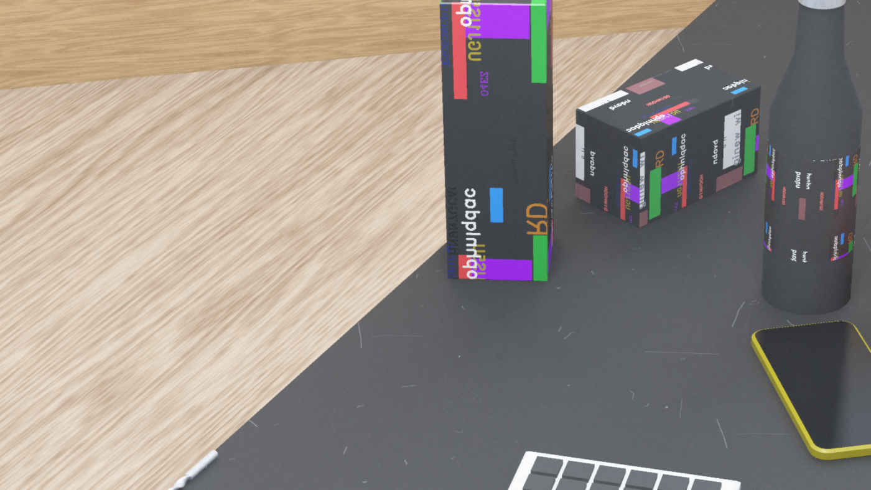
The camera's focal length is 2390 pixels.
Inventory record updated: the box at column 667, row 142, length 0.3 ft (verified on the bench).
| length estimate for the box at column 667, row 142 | 0.3 ft |
